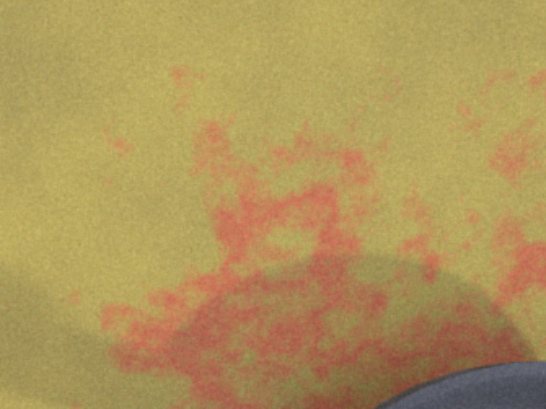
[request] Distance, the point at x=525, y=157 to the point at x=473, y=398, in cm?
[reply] 6.2 centimeters or so.
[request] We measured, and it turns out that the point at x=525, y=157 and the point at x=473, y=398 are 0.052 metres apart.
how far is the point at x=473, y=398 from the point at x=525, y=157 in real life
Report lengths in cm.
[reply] I get 5.2 centimeters.
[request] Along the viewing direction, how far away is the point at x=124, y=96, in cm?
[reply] The depth is 10 centimeters.
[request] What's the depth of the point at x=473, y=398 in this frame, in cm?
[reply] 12.1 centimeters.
